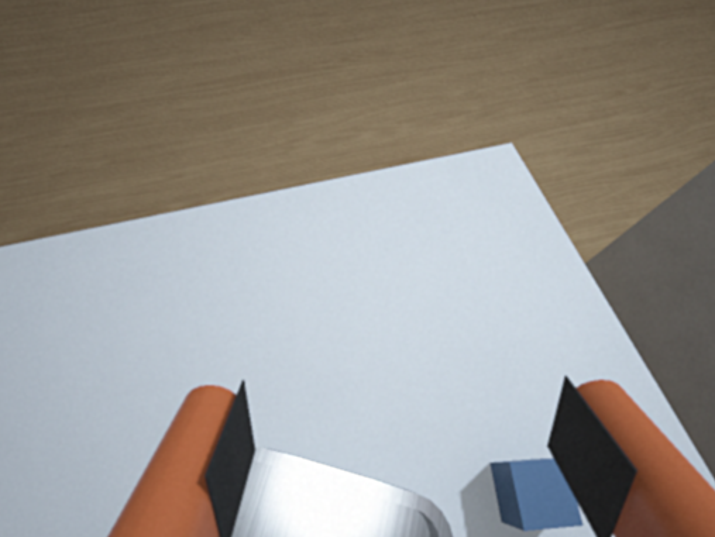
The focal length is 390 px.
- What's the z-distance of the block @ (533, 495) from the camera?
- The z-distance from the camera to the block @ (533, 495) is 0.161 metres.
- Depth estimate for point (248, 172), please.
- The camera sees point (248, 172) at a depth of 1.07 metres.
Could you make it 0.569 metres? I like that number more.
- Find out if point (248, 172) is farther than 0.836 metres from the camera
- yes
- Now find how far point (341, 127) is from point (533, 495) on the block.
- The Euclidean distance from point (533, 495) on the block to point (341, 127) measures 1.126 metres.
